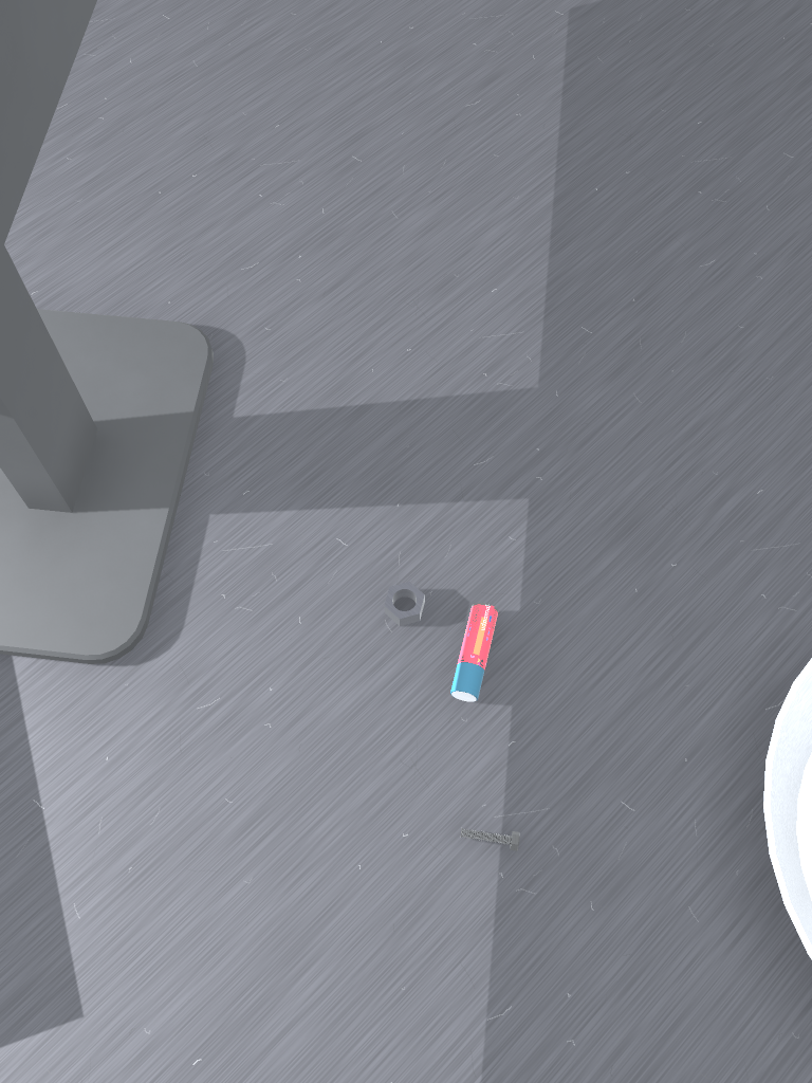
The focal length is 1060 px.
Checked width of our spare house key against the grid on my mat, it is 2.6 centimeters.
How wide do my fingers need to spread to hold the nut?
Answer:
Around 2 centimeters
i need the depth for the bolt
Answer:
Around 50.8 centimeters
